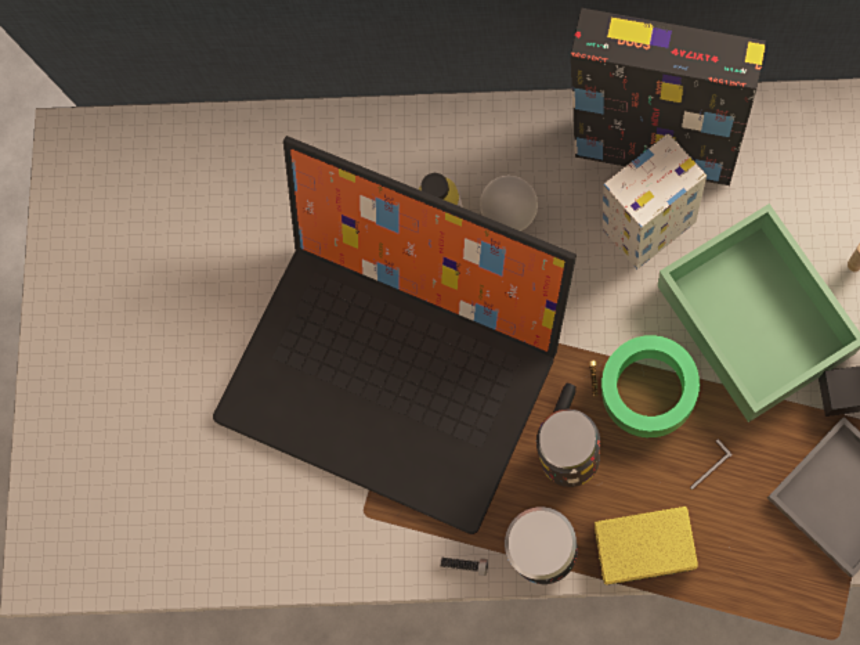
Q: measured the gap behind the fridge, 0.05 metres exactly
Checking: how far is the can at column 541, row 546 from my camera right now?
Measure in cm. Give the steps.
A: Actual span: about 7.4 cm
Endpoints: (505, 546), (577, 546)
Apparent span = 577 - 505 = 72 px
Focal length: about 1340 px
Depth = focal length * actual span / apparent span = 1340 * 7.4 / 72 = 137.7 cm
